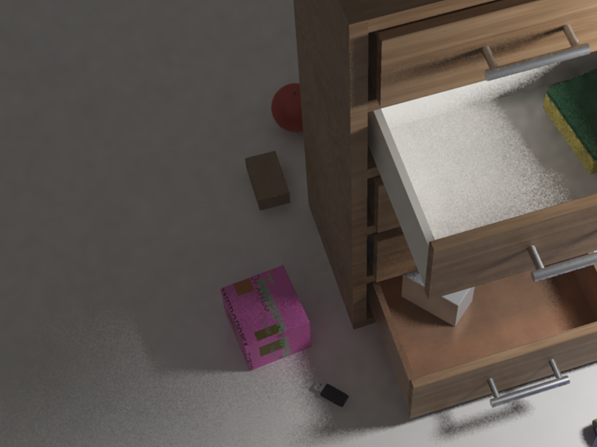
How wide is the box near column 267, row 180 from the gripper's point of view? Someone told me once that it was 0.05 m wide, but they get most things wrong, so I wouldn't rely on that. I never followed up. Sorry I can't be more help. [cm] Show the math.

Distance from the camera ~ 170.3 cm
Opposite edges: (252, 185), (283, 175)
Apparent size = sqrt((283 - 252)**2 + (185 - 175)**2) = 33 px
Focal length ~ 1220 px
Actual size = distance from the camera * apparent size / focal length = 170.3 * 33 / 1220 = 4.6 cm
